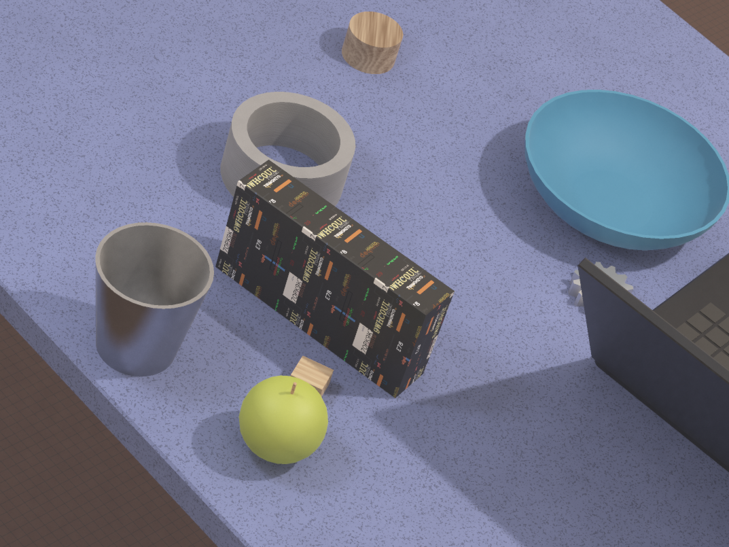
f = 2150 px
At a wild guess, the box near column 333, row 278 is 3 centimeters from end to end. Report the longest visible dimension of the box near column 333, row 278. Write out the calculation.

Depth ≈ 160.3 cm
Endpoints: (231, 207), (432, 349)
Size in the image = √((432 - 231)² + (349 - 207)²) = 246 px
Real size = depth × size in the image / focal length = 160.3 × 246 / 2150 = 18.3 cm
